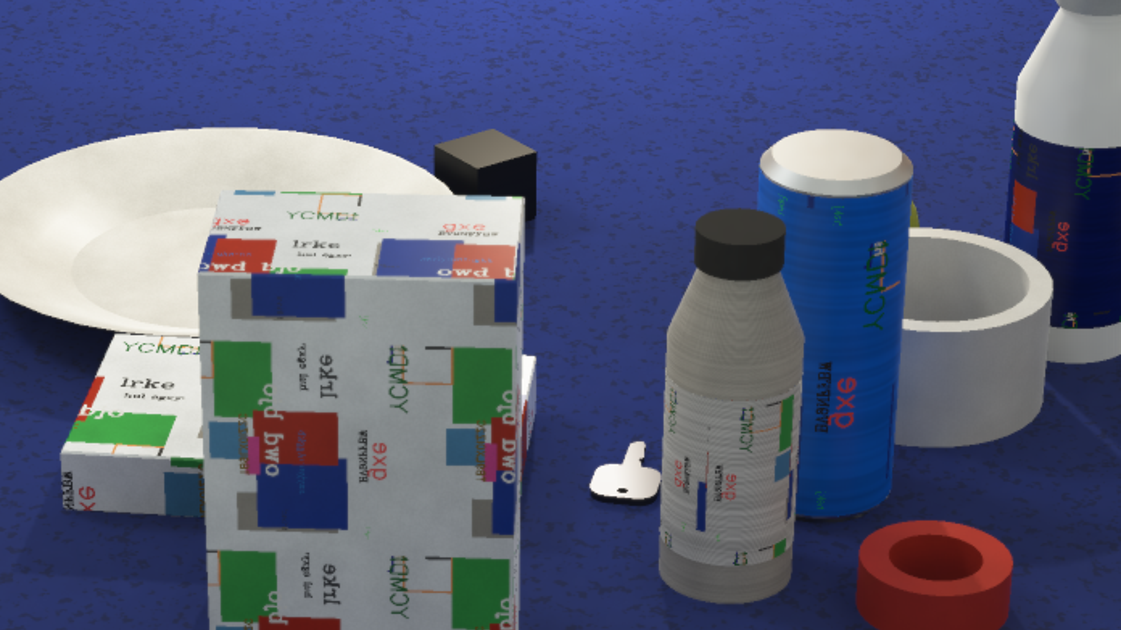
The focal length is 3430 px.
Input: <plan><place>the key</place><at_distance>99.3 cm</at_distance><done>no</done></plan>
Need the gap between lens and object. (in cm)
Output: 125.5 cm
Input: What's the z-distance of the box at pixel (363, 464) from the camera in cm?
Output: 105.9 cm
